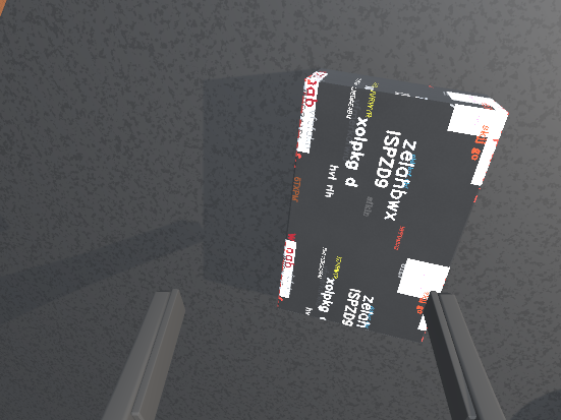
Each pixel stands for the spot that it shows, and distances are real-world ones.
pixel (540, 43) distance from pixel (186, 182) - 19 cm
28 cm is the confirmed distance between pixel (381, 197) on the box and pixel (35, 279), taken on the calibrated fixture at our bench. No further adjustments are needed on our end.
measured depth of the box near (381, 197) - 16 cm
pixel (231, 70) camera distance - 20 cm
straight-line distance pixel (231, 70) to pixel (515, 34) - 13 cm
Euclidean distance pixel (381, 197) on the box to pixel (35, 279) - 28 cm
